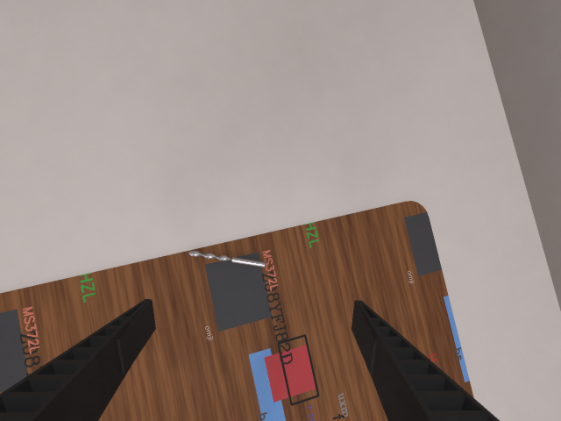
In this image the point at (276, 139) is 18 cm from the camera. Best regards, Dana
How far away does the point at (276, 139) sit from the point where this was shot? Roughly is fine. According to the information above, 18 cm.
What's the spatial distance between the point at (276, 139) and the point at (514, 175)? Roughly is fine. 21 cm
